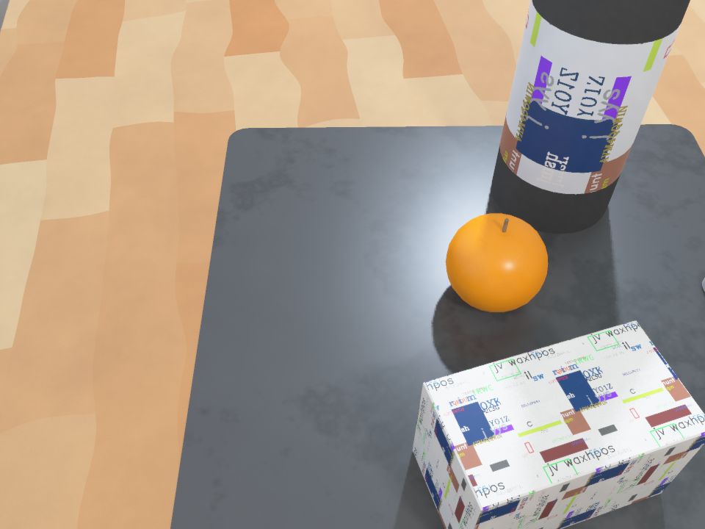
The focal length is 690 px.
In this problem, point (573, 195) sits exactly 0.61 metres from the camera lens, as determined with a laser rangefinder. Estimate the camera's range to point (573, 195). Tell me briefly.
Point (573, 195) is at a depth of 0.61 metres.
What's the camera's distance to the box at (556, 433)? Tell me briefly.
The range from the camera to the box at (556, 433) is 0.411 metres.
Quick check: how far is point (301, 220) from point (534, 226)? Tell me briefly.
Measured in 3D, the distance from point (301, 220) to point (534, 226) is 0.219 metres.
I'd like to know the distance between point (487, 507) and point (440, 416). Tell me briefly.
In the real scene, point (487, 507) and point (440, 416) are separated by 0.059 metres, point to point.
